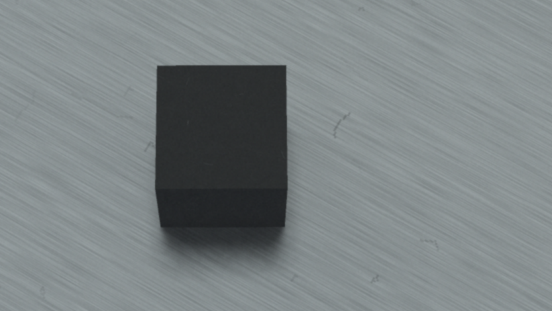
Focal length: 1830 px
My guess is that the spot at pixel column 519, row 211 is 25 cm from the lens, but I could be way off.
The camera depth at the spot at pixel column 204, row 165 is 48.5 cm.
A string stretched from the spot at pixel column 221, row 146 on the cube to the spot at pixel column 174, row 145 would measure 1.3 cm.
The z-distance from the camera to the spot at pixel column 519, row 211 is 51.9 cm.
